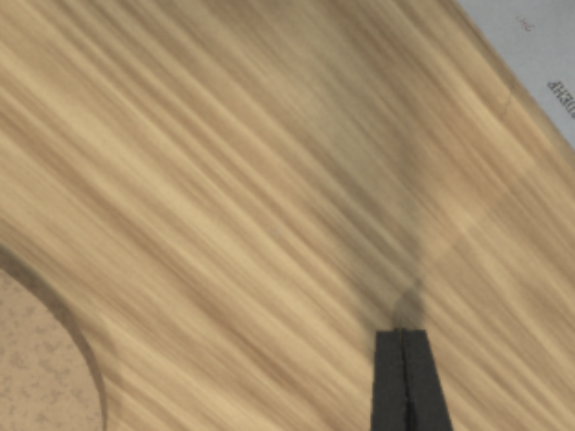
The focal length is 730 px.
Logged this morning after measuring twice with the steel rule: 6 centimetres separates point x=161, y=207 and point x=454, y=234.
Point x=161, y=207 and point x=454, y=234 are 6 centimetres apart.
